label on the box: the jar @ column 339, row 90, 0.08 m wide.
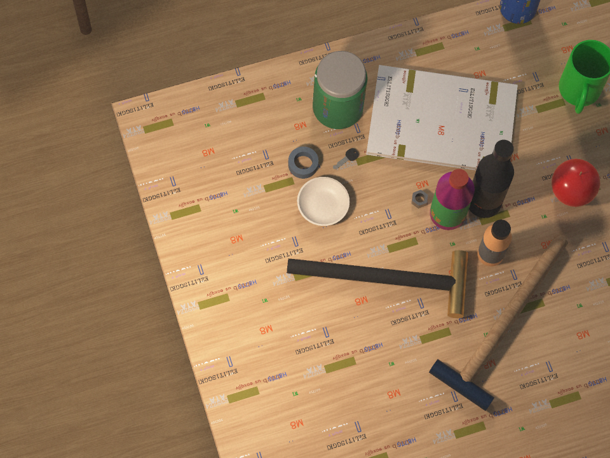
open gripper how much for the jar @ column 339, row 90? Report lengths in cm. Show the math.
Actual size ≈ 8.0 cm, as given
Answer: 8.0 cm
